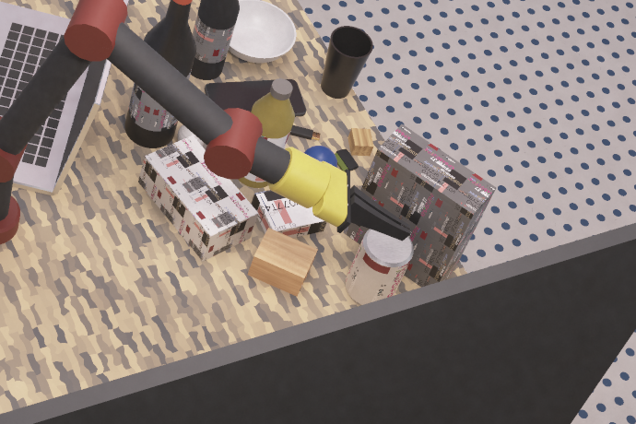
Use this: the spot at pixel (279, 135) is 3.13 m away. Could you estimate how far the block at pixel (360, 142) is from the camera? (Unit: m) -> 3.35
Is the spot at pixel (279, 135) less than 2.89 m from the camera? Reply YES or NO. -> NO
